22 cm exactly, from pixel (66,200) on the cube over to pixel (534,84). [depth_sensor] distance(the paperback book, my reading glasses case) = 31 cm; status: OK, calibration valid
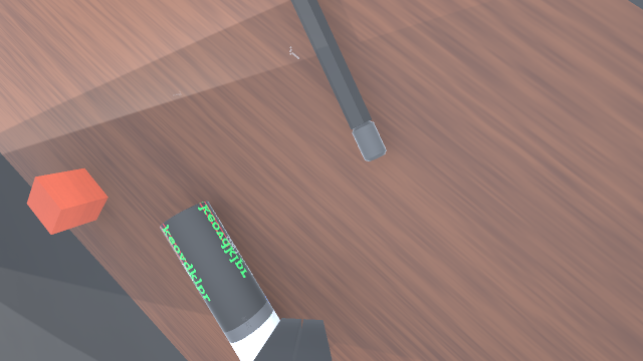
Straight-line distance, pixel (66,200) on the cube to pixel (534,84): 22 cm.
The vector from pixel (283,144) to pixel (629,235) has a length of 12 cm.
